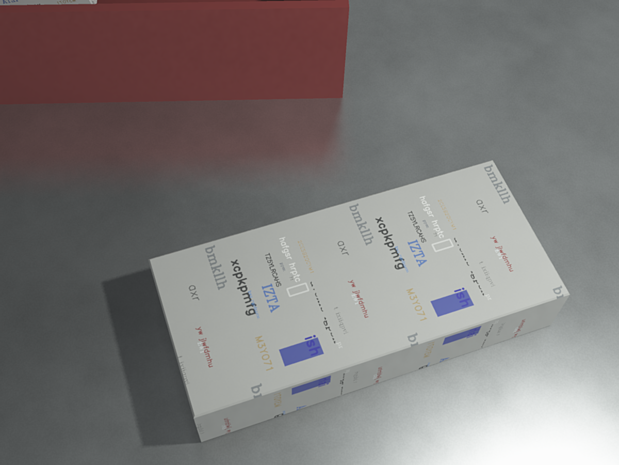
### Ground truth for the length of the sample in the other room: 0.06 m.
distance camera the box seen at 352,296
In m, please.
0.401

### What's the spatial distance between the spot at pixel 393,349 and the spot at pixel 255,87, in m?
0.198

